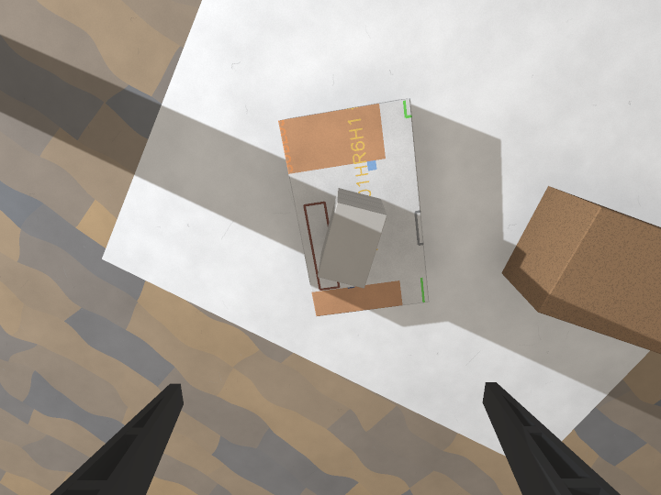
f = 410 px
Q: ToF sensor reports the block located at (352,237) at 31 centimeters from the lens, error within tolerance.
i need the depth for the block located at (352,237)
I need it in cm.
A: 31 centimeters.
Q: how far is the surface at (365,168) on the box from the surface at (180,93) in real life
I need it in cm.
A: Approximately 20.4 centimeters.
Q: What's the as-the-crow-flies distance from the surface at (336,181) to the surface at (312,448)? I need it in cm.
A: Approximately 38 centimeters.
